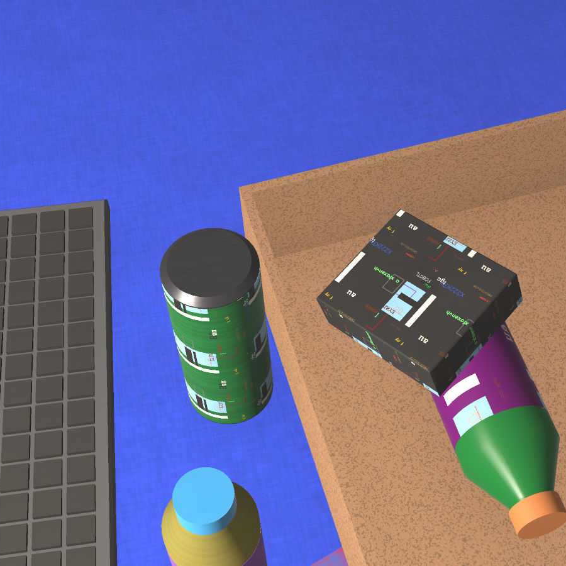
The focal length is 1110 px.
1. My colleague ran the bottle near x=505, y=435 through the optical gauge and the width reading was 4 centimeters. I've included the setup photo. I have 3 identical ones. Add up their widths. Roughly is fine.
That comes to 12 centimeters.
